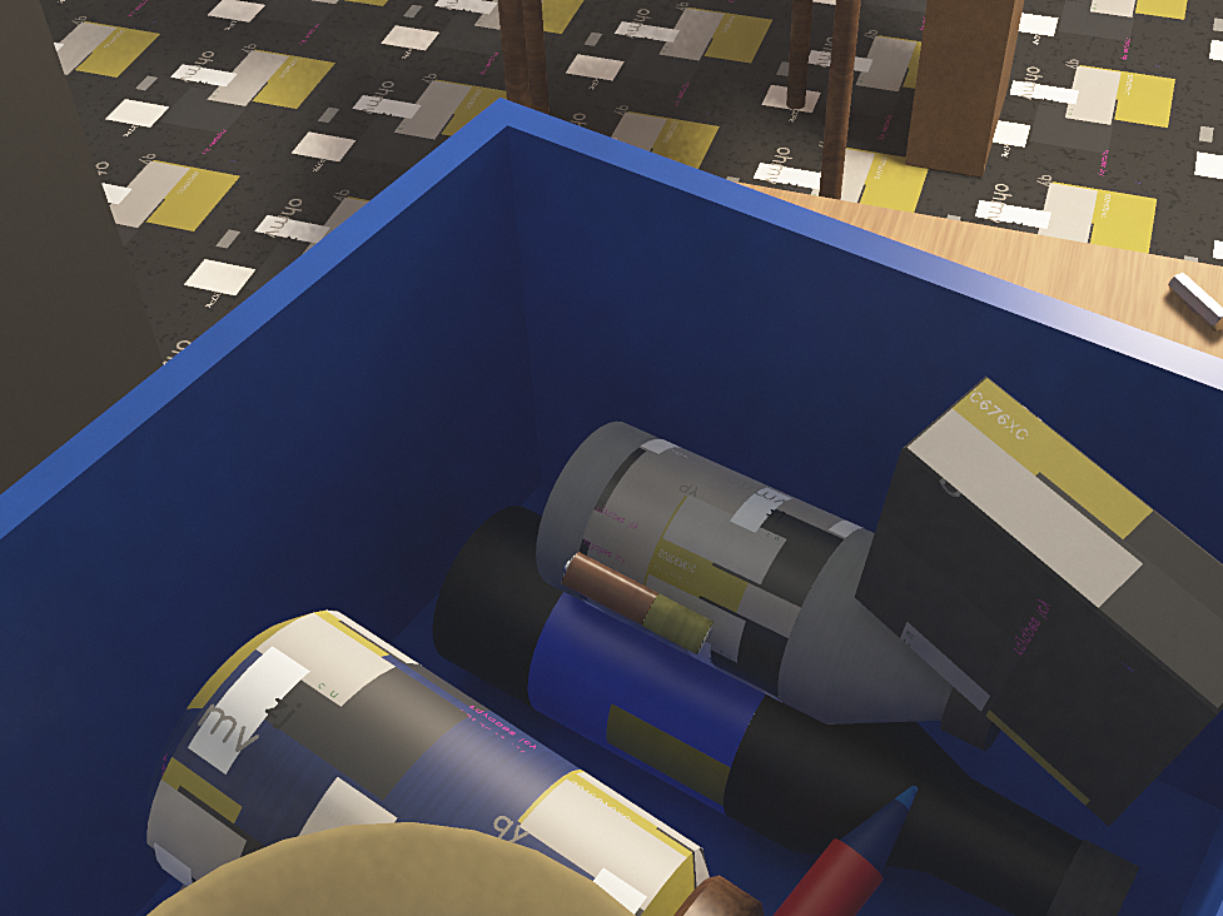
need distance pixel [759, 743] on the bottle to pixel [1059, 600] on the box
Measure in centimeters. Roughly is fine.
14 centimetres.
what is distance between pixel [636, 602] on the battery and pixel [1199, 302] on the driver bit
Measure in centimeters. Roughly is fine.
36 centimetres.
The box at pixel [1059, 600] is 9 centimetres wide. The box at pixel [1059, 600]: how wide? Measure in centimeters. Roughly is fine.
9 centimetres.
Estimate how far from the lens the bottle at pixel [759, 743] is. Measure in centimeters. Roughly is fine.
46 centimetres.
